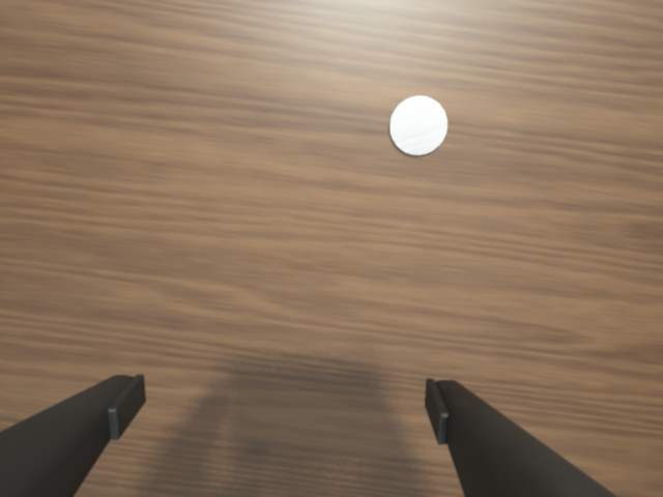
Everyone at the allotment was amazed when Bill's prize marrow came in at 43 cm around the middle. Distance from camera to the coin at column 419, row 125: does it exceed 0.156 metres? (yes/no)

yes

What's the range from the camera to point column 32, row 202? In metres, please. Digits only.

0.215

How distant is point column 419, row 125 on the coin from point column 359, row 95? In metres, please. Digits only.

0.028

